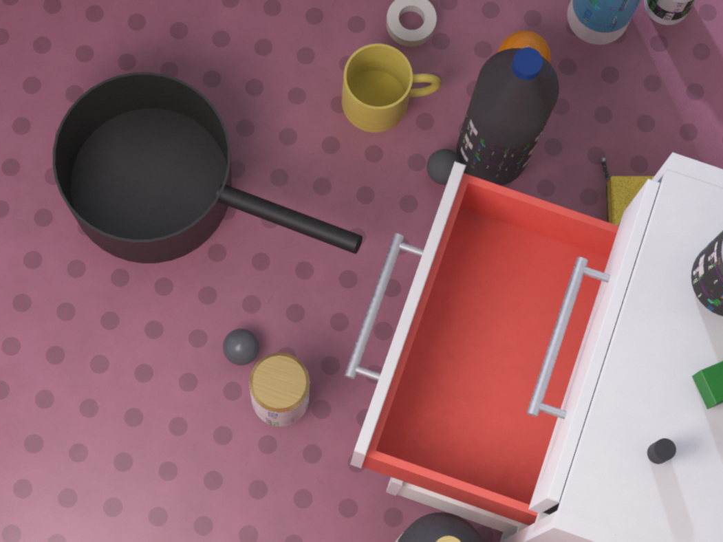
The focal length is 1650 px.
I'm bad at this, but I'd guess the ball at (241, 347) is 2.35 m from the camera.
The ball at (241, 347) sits 1.88 m from the camera.
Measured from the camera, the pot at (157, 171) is 1.96 m away.
